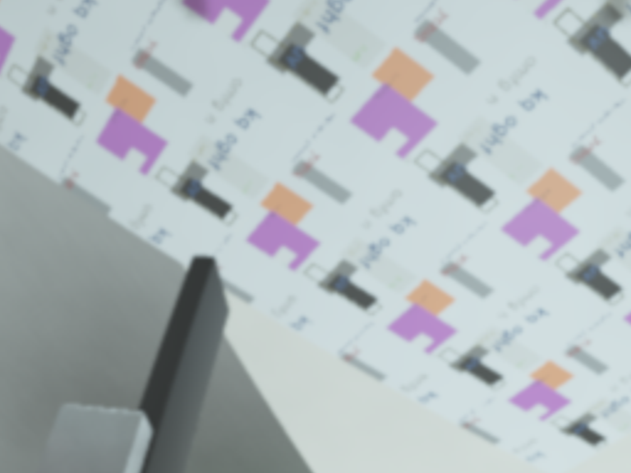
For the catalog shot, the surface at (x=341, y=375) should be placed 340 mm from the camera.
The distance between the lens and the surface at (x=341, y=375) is 278 mm.
